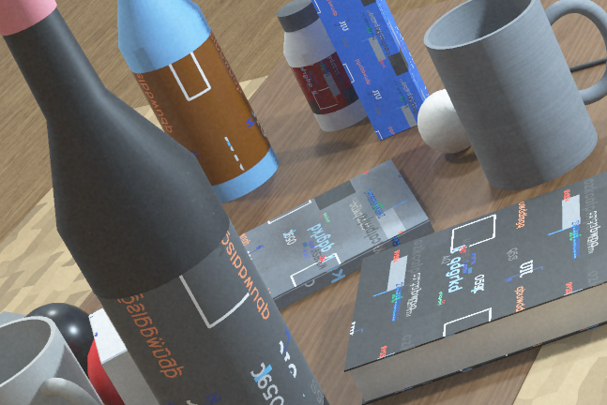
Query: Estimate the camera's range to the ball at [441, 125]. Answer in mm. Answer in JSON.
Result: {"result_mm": 1249}
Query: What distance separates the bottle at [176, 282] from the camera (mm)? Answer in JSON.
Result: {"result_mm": 910}
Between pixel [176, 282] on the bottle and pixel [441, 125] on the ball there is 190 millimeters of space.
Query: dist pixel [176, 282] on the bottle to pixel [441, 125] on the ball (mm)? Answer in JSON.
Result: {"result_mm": 190}
